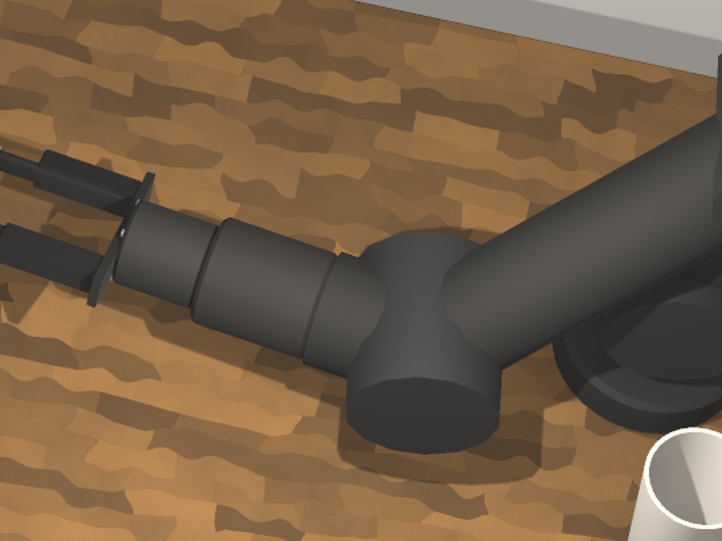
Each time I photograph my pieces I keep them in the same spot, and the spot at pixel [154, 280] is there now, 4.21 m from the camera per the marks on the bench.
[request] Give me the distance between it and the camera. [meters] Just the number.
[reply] 4.21
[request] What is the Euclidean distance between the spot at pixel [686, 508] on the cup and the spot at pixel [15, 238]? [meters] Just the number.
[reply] 0.49
